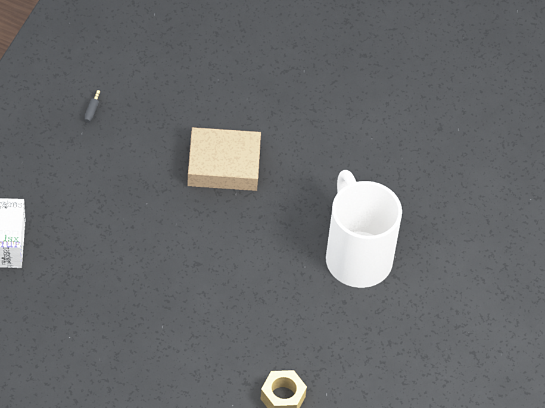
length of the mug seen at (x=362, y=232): 0.11 metres
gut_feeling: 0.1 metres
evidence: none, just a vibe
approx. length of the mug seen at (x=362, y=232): 0.11 metres
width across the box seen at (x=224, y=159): 0.07 metres
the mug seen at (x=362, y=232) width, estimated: 0.07 metres
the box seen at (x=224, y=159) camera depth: 2.36 metres
